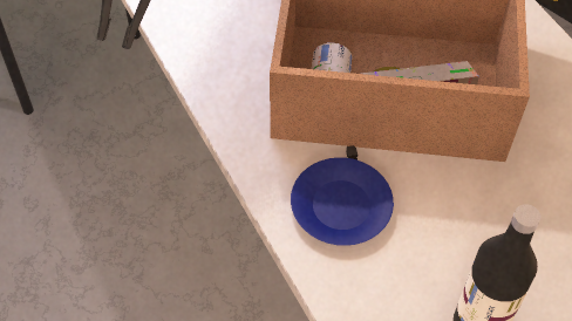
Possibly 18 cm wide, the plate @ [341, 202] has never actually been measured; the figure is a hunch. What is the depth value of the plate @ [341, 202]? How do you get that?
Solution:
True span ≈ 15.7 cm
Edge pixels: (291, 201), (393, 201)
Span in pixels = 393 - 291 = 102 px
Focal length ≈ 910 px
Depth = focal length × true span / span in pixels = 910 × 15.7 / 102 = 140.1 cm
